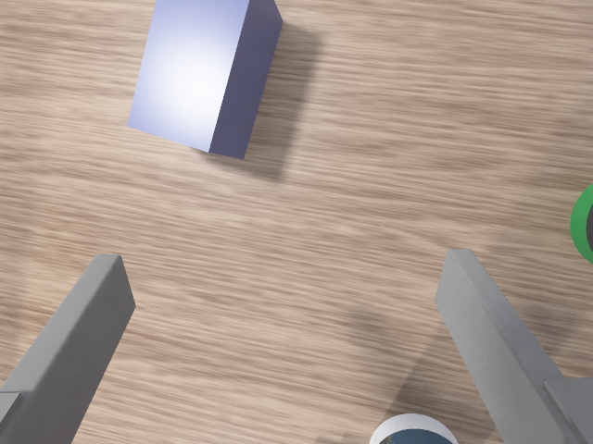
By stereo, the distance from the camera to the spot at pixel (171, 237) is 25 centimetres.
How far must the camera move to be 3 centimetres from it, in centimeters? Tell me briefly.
That would be 22 centimetres.

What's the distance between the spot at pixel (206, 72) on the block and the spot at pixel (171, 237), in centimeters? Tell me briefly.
11.7 centimetres

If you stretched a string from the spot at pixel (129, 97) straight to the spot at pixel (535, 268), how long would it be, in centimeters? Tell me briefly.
I get 27.2 centimetres.

